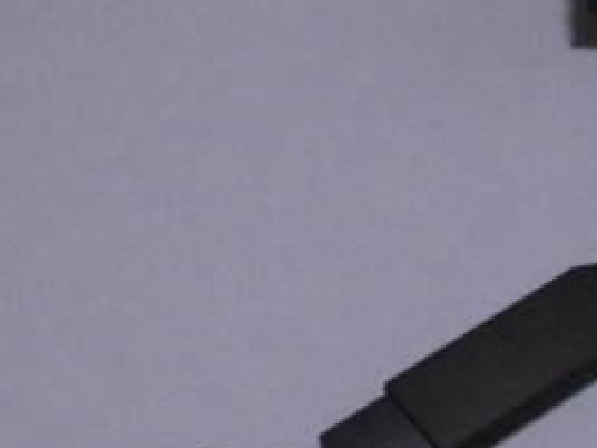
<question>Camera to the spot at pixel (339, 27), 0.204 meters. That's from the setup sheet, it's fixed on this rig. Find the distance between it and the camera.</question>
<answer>0.204 meters</answer>
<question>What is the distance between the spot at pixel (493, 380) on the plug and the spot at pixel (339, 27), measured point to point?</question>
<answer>about 0.088 meters</answer>
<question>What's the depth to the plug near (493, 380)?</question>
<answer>about 0.143 meters</answer>
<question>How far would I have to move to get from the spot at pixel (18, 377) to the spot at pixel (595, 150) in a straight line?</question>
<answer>about 0.103 meters</answer>
